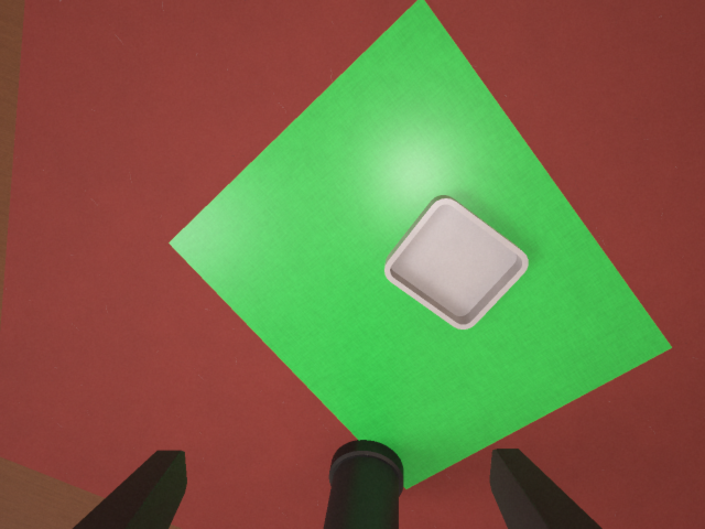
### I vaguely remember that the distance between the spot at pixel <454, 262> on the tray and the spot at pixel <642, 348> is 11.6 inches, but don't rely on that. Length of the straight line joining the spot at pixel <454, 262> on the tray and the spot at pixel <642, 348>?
8.3 inches

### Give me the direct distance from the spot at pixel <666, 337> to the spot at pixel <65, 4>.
25.6 inches

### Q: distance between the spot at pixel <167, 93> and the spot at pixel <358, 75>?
7.1 inches

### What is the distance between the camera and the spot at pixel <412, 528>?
19.9 inches

